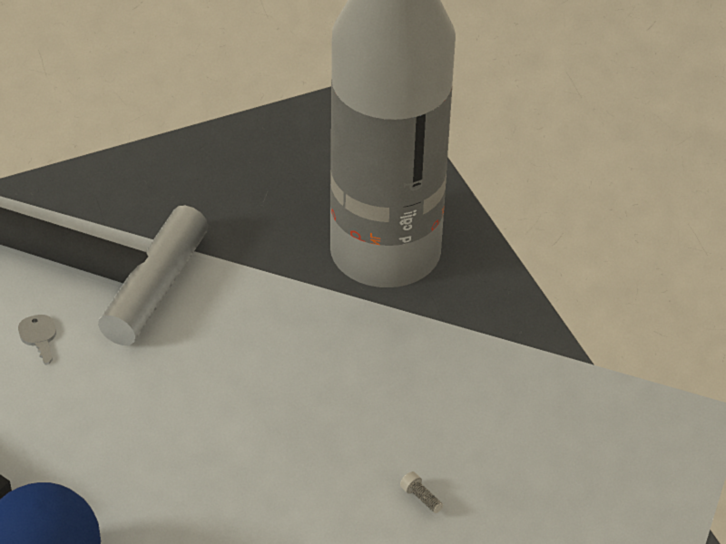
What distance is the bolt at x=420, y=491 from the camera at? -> About 45.2 inches.
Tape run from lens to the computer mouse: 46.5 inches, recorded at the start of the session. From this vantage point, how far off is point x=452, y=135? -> About 108 inches.
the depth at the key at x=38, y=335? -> About 48.8 inches.
